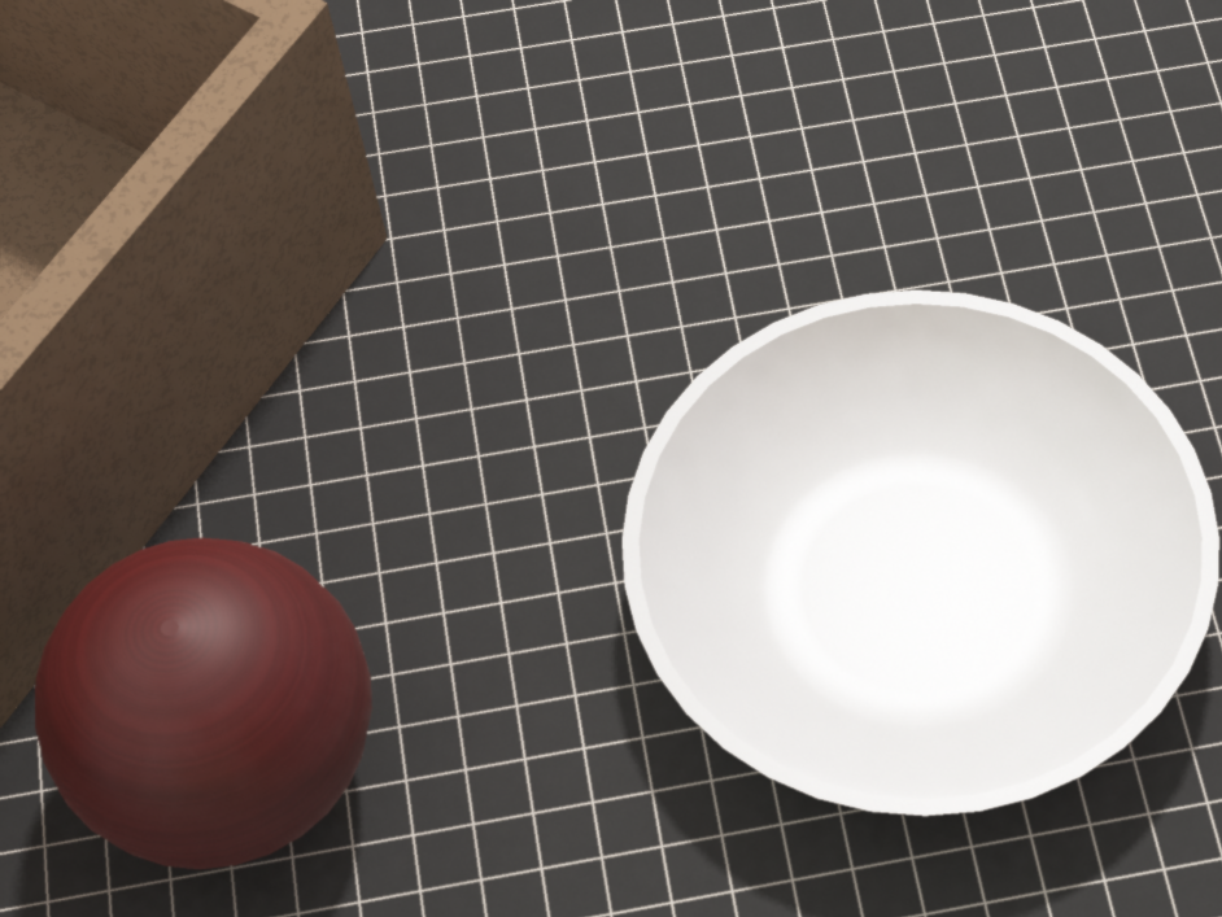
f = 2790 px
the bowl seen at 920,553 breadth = 10.9 cm
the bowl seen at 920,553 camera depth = 53.2 cm
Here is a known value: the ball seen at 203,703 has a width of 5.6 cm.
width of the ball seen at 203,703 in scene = 5.6 cm
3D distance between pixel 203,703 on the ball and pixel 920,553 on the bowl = 14.1 cm
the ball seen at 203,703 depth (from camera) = 46 cm
